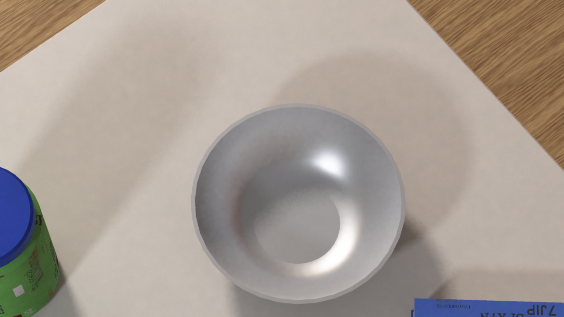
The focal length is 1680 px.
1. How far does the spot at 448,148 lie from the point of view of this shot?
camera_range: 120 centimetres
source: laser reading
120 centimetres.
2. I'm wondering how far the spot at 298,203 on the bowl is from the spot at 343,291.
Approximately 9 centimetres.
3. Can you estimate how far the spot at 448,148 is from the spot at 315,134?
Approximately 10 centimetres.
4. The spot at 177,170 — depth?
Approximately 119 centimetres.
